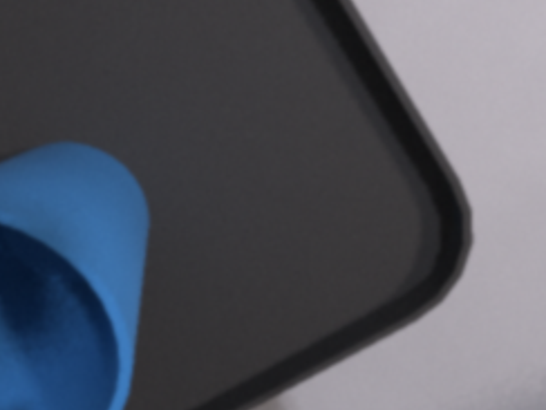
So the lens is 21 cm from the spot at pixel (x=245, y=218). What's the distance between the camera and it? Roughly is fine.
21 cm.

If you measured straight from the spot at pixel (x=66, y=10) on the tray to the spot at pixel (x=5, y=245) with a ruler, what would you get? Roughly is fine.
7 cm.

